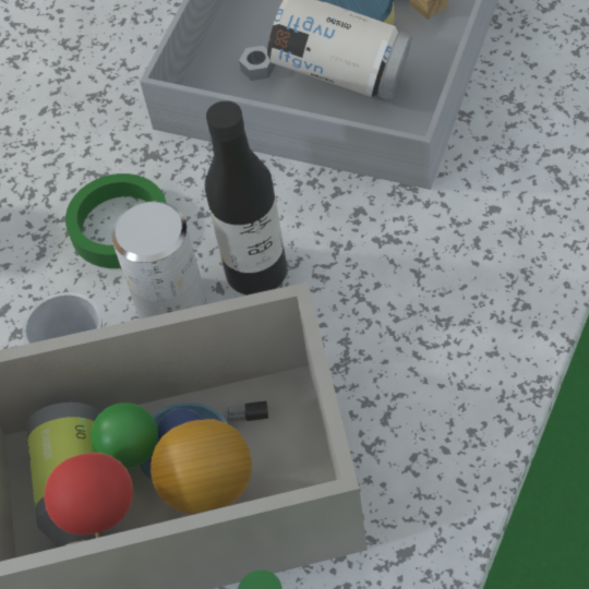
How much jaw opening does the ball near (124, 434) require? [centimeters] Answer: 5.4
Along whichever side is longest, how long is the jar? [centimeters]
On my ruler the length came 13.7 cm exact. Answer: 13.7
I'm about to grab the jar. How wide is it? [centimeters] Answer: 7.5
